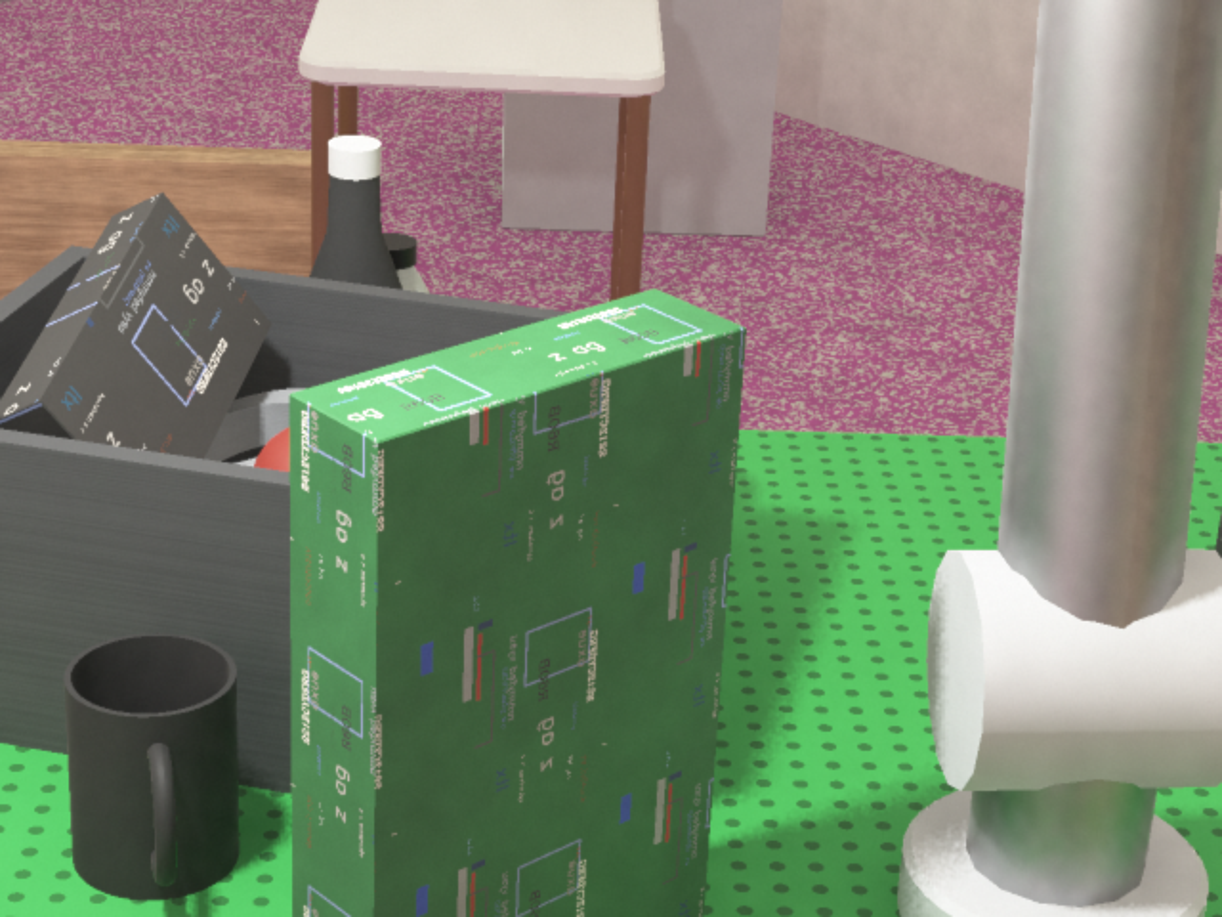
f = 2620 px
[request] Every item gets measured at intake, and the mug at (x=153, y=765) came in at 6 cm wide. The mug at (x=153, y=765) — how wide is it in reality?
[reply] It's 6 cm.
